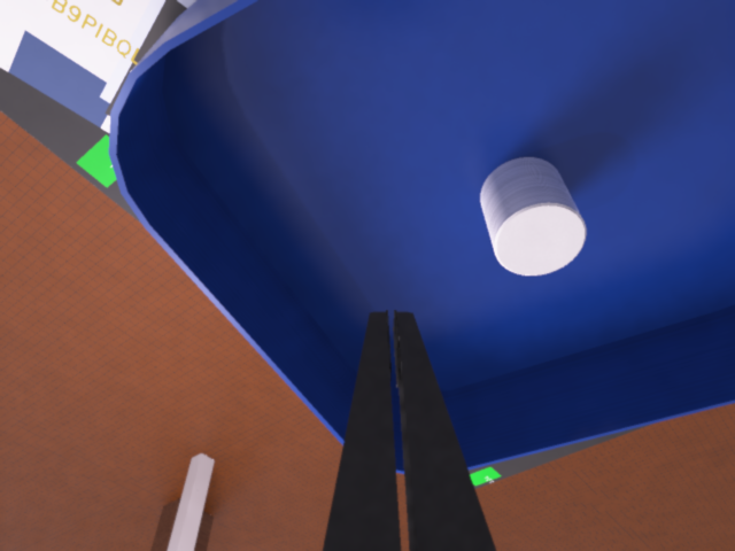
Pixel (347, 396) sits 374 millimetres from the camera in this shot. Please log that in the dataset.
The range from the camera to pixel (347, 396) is 374 millimetres.
